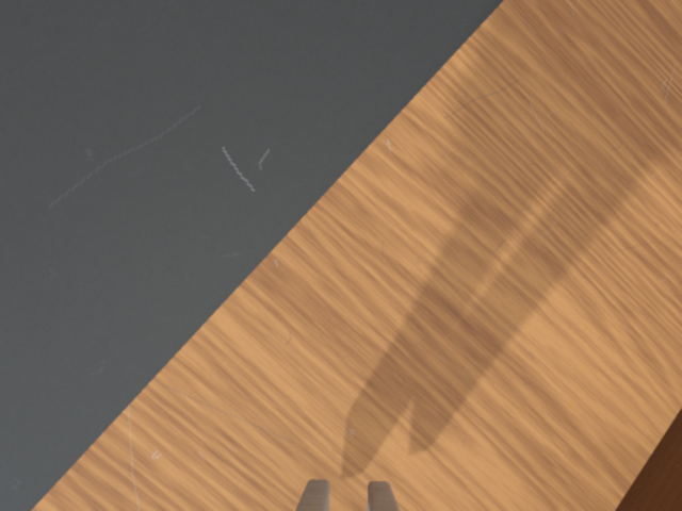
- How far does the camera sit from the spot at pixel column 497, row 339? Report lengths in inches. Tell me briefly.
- The spot at pixel column 497, row 339 is at a depth of 6.3 inches.
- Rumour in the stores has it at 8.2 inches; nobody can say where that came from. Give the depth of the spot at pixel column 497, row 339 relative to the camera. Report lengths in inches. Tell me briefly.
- The spot at pixel column 497, row 339 is at a depth of 6.3 inches.
